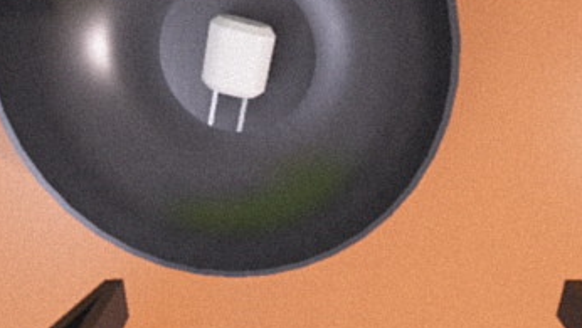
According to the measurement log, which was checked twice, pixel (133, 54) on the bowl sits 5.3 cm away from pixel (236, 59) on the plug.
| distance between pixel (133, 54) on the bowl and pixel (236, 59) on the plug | 5.3 cm |
